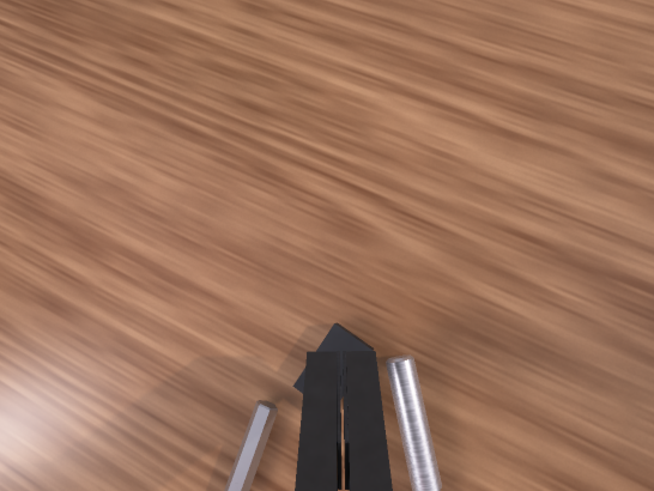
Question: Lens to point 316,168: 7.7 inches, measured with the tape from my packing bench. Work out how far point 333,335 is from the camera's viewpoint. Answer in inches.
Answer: The depth is 6.9 inches.

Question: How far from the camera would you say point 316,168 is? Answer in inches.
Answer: The depth is 7.7 inches.

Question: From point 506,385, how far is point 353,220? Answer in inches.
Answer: I get 3.5 inches.

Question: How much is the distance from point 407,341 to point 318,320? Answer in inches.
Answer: It comes to 1.5 inches.

